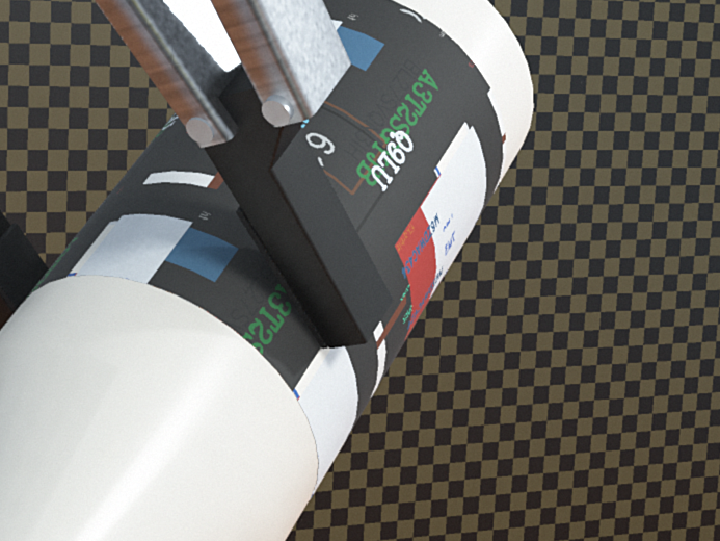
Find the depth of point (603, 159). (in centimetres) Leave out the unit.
356.2

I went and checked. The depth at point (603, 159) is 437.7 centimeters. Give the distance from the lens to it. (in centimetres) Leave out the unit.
437.7

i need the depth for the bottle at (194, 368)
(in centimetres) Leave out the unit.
37.8

